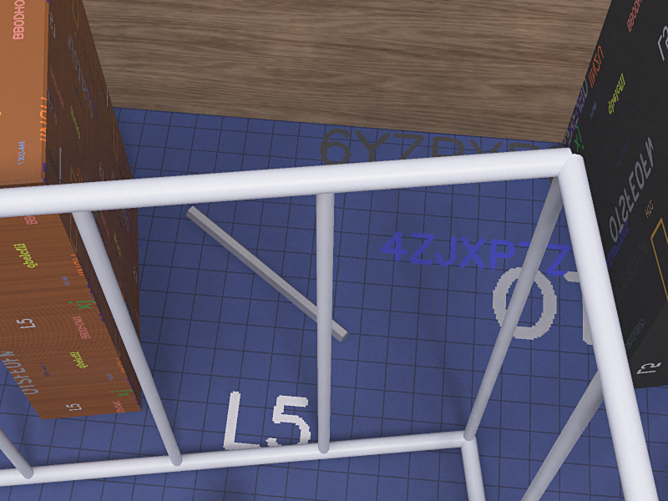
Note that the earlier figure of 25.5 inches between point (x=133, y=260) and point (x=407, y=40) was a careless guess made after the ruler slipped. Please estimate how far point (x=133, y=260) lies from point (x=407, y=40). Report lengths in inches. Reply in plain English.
Roughly 34.9 inches in a straight line.
